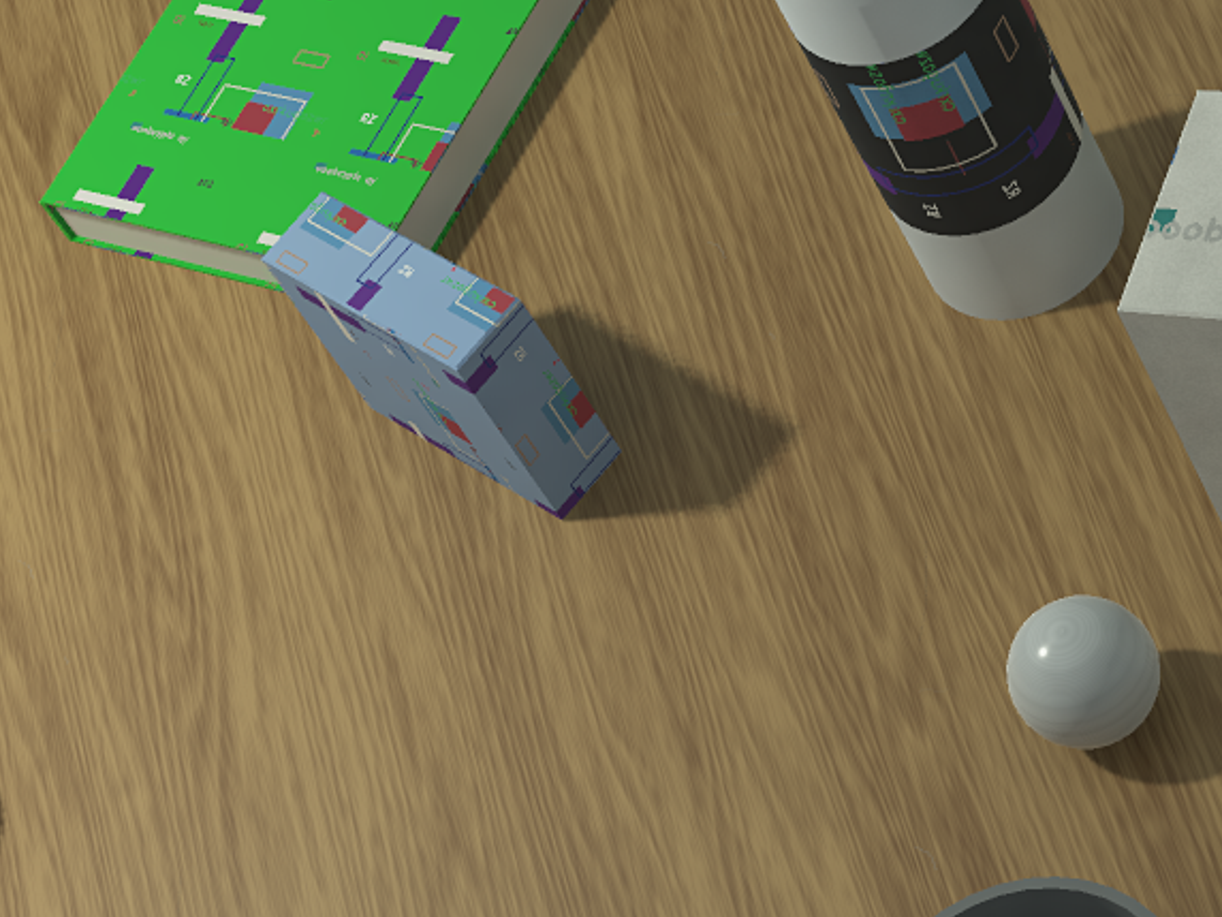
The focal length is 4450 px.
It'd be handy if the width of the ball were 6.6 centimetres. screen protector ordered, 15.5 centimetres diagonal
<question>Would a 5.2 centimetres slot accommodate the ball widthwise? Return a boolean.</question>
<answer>True</answer>
